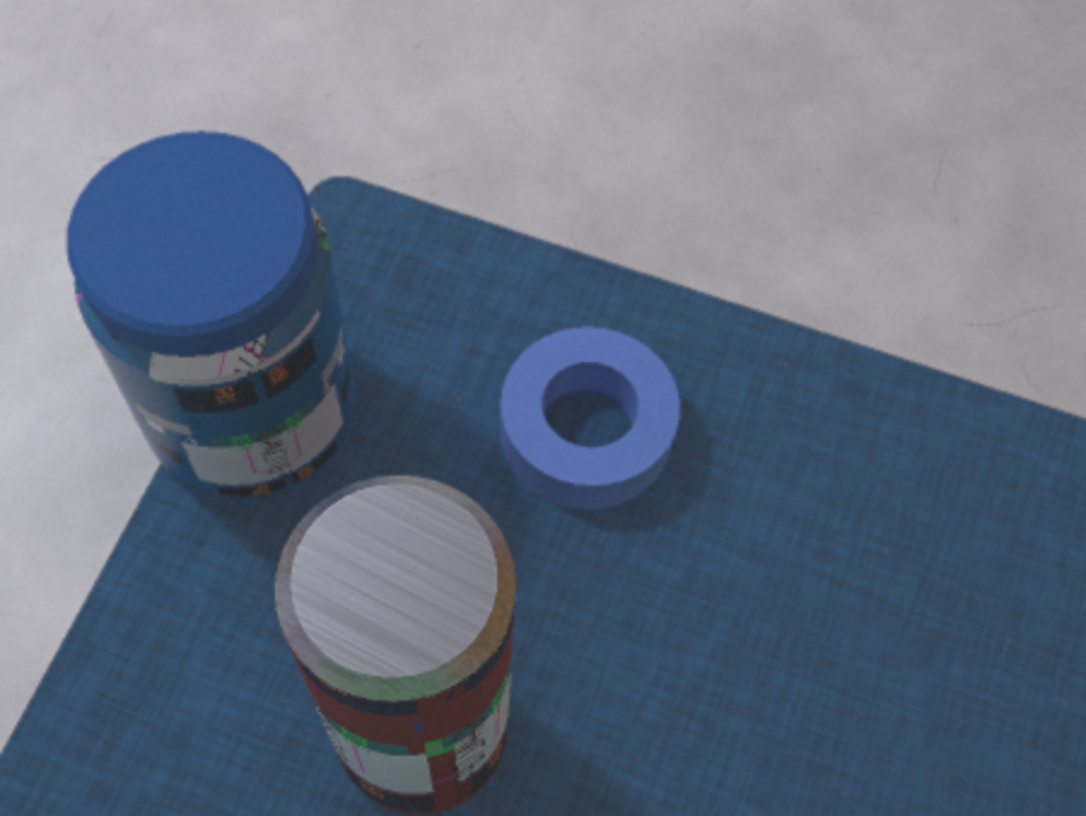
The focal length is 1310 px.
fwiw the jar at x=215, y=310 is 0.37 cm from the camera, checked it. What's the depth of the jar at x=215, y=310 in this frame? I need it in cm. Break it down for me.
0.37 cm can't be right, so I'll go by the picture.
True size ≈ 6.9 cm
Edge pixels: (109, 367), (329, 257)
Size in pixels = √((329 - 109)² + (367 - 257)²) = 246 px
Distance = focal length · true size / size in pixels = 1310 · 6.9 / 246 = 36.7 cm
